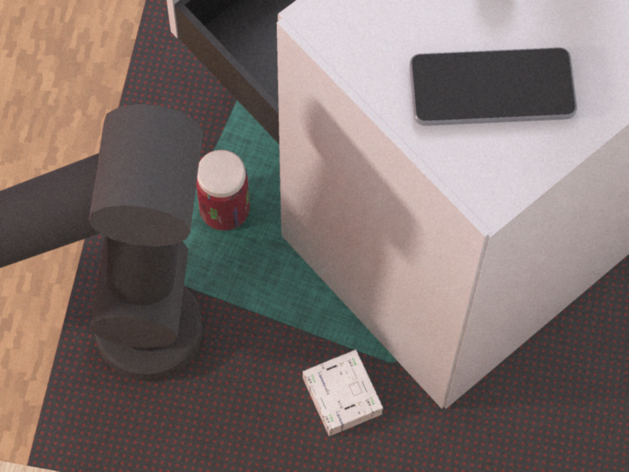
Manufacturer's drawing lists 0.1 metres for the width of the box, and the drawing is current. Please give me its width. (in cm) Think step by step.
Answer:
True size ≈ 10.0 cm (given)
So the width is 10.0 cm.
